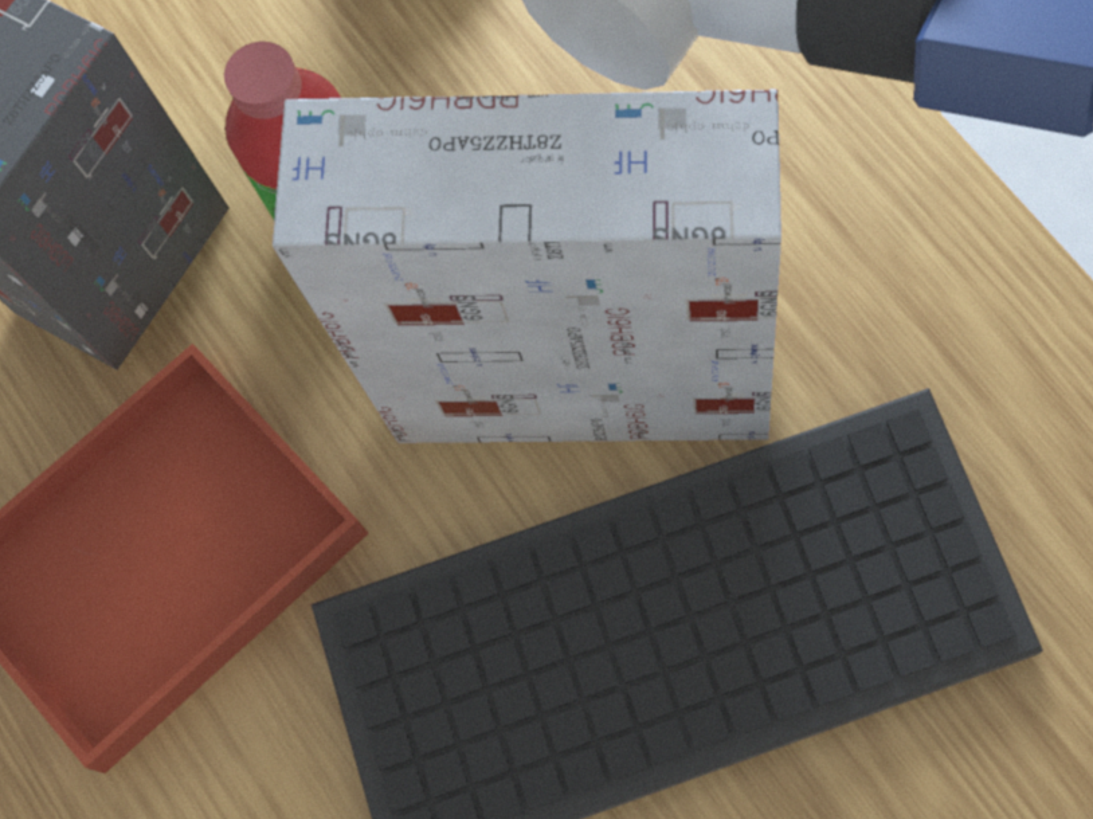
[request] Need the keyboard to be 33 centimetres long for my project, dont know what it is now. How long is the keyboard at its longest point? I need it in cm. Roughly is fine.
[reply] 30 centimetres
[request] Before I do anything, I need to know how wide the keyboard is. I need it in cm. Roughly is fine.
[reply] 13 centimetres
